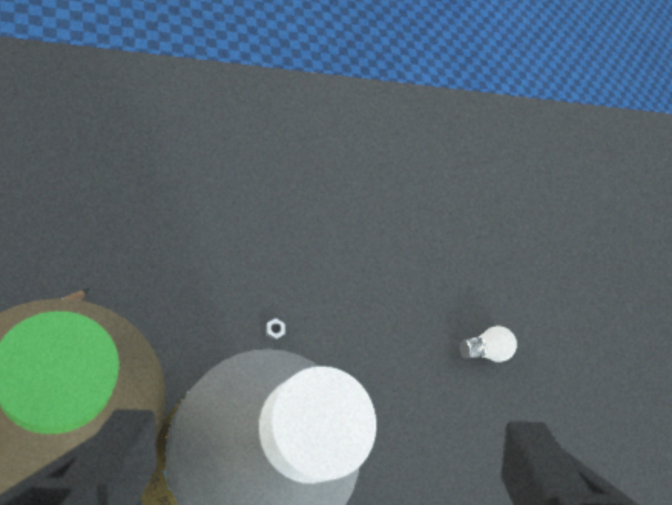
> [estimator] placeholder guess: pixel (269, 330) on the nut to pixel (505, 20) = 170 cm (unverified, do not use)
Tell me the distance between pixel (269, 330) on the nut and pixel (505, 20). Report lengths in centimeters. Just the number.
178.7
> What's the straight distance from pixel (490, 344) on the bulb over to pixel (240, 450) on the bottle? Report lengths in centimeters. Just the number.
23.3
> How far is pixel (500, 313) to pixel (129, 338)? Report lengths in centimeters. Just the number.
27.3
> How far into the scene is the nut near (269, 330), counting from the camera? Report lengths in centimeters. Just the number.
35.3
